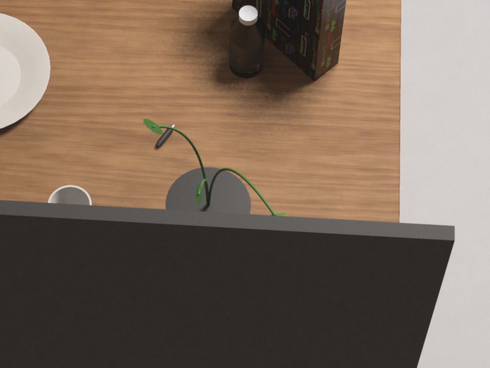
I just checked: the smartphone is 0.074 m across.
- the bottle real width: 0.06 m
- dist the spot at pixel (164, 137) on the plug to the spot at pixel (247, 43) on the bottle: 0.2 m
